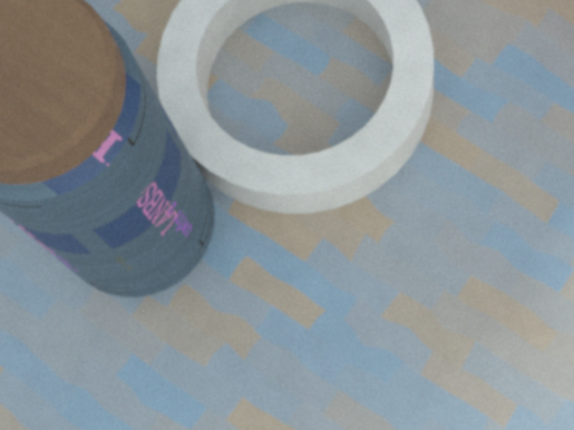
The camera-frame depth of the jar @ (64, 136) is 12 in.
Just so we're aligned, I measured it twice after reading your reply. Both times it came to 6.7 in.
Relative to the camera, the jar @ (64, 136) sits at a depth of 6.7 in.
